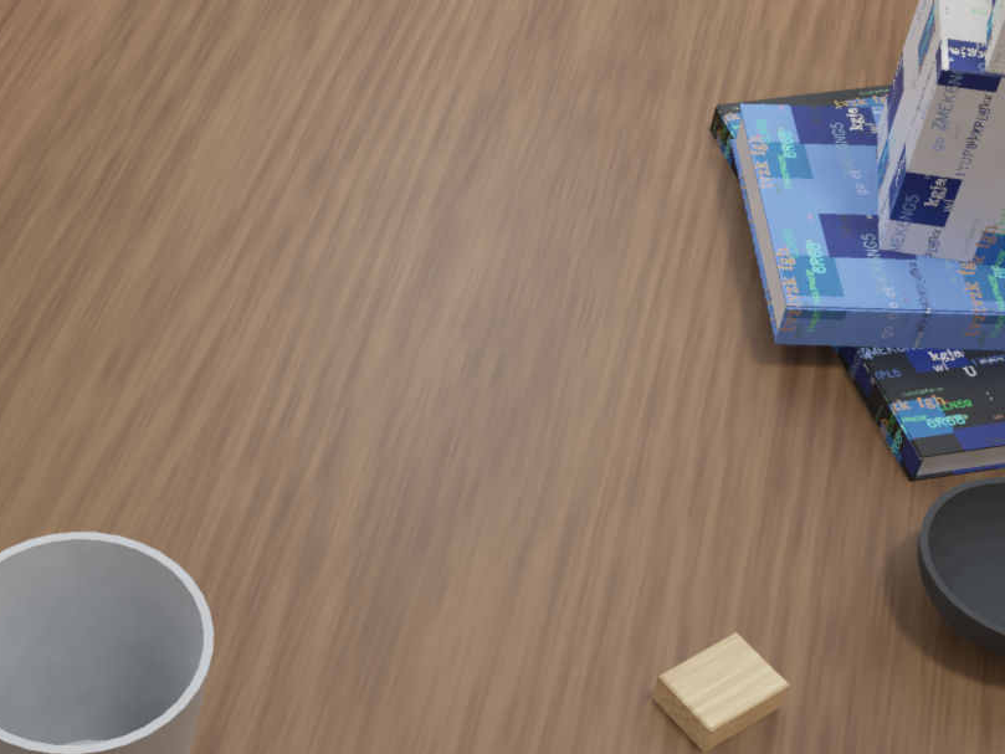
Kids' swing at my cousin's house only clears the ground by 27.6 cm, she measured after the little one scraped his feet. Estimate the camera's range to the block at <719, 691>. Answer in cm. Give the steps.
Real size ≈ 4.1 cm
Edge pixels: (674, 718), (766, 663)
Size in the image = sqrt((766 - 674)^2 + (718 - 663)^2) = 107 px
Focal length ≈ 1900 px
Depth = focal length * real size / size in the image = 1900 * 4.1 / 107 = 72.8 cm
